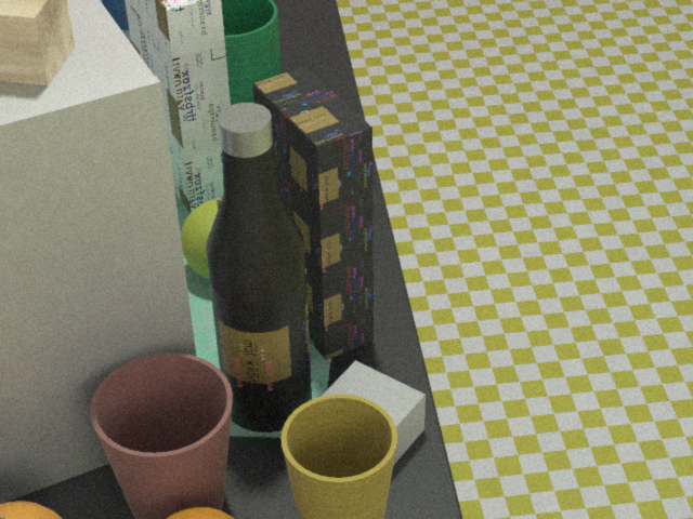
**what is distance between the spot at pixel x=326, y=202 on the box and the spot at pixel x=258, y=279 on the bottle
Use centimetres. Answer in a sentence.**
The straight-line distance between the spot at pixel x=326, y=202 on the box and the spot at pixel x=258, y=279 on the bottle is 7.9 centimeters.

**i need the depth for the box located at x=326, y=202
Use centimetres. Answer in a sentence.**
The distance between the lens and the box located at x=326, y=202 is 80.5 centimeters.

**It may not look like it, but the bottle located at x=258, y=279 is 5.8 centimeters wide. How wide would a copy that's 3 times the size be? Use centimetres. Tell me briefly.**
That comes to 17.4 centimeters.

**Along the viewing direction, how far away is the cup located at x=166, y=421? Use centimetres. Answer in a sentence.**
Seen from the camera, the cup located at x=166, y=421 lies at a depth of 79.8 centimeters.

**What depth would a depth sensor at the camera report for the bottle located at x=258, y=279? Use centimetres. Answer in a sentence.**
Along the camera's viewing axis, the bottle located at x=258, y=279 is 75.4 centimeters out.

